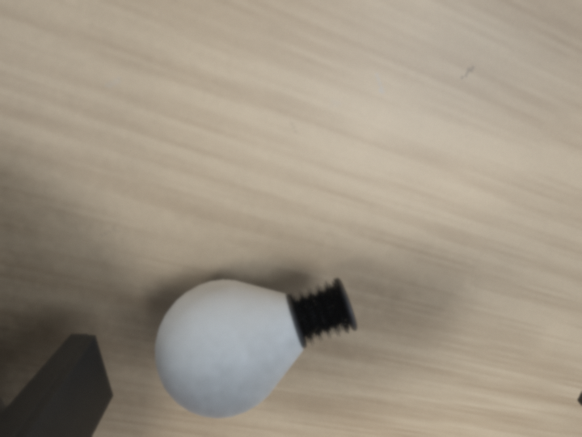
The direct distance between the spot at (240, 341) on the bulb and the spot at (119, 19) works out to 7.2 centimeters.
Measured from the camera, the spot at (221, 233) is 10 centimeters away.
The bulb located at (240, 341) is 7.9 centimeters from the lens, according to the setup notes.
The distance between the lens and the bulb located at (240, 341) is 7.9 centimeters.
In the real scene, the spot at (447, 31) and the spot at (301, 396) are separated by 11.2 centimeters, point to point.
